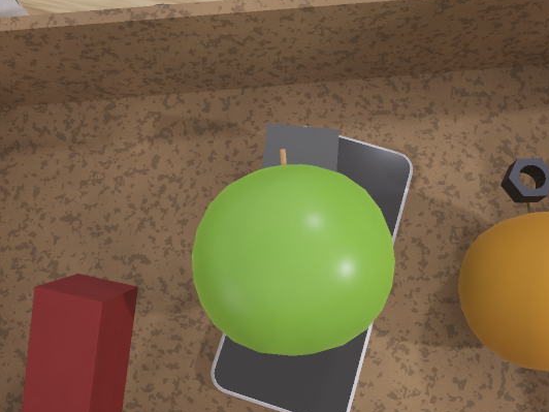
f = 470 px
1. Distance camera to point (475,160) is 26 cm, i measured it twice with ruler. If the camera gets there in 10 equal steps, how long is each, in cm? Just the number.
2.6
